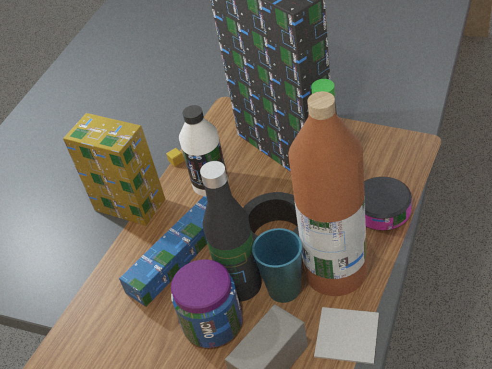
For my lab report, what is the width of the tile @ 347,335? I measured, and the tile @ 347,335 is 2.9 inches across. 2.9 inches
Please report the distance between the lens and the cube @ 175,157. 45.9 inches
